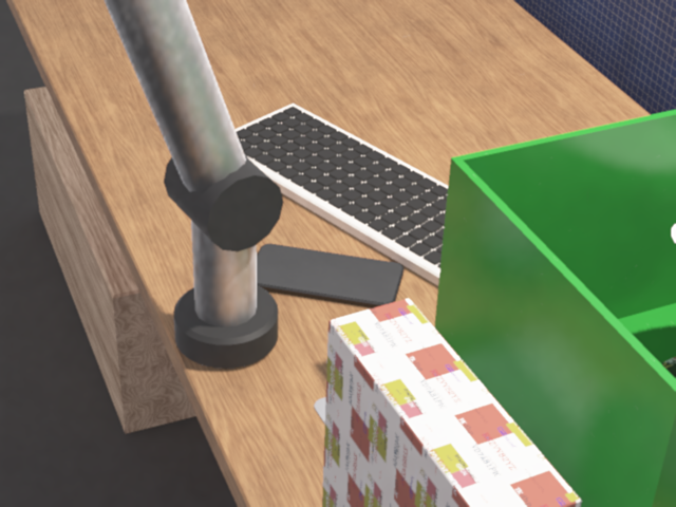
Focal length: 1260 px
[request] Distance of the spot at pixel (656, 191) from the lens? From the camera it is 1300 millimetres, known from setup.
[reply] 1300 millimetres
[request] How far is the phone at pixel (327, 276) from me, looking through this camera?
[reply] ~1430 millimetres
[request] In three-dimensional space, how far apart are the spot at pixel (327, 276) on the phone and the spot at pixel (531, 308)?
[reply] ~387 millimetres
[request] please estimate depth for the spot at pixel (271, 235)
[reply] ~1509 millimetres
